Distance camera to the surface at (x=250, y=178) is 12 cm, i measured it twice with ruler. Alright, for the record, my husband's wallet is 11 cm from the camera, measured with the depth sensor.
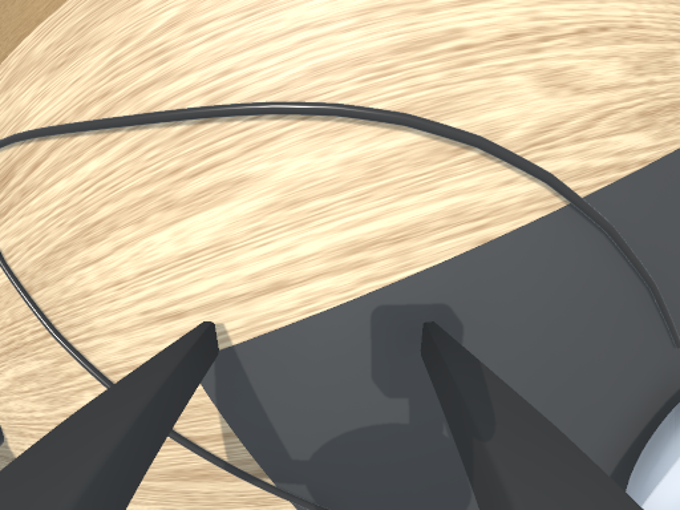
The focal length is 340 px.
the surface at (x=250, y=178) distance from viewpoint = 12 cm.
